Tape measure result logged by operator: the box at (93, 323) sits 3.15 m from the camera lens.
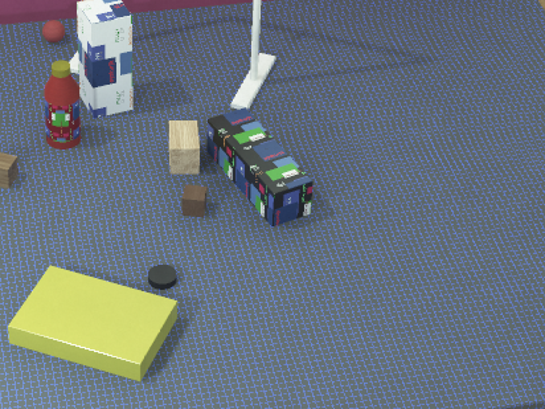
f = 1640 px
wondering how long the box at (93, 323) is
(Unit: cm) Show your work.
Depth = 315.0 cm (as stated)
Edges: (23, 301), (163, 342)
Apparent size = sqrt((163 - 23)**2 + (342 - 301)**2) = 146 px
True size = depth * apparent size / focal length = 315.0 * 146 / 1640 = 28.0 cm
